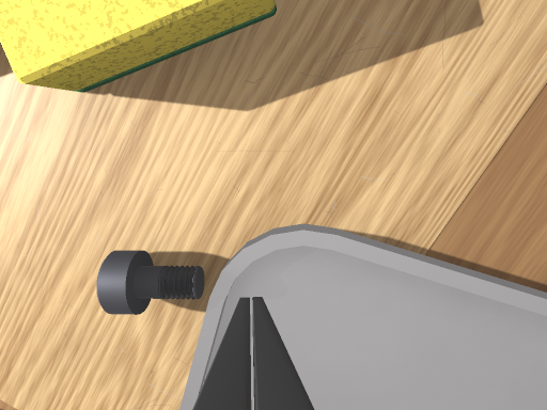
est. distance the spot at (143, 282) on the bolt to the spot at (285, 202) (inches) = 3
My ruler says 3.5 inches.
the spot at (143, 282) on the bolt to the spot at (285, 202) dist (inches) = 3.5
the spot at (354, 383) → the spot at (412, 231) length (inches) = 3.9
